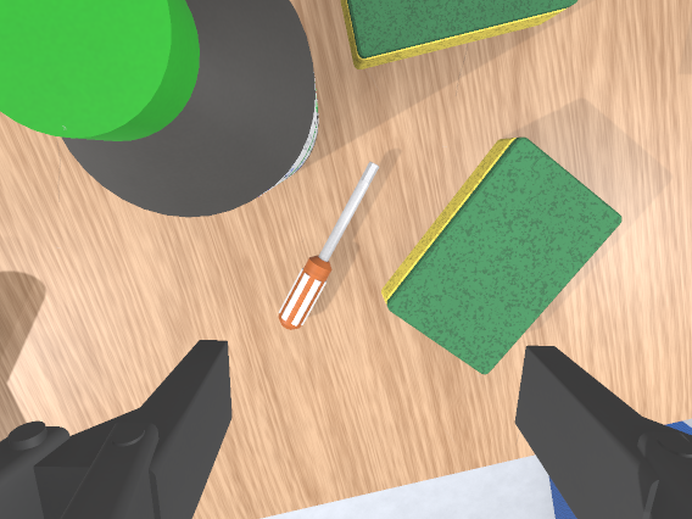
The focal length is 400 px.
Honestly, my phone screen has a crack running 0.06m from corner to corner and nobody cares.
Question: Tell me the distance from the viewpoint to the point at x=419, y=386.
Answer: That's 0.245m.

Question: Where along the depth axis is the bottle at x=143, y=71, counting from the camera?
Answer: Its depth is about 0.054m.

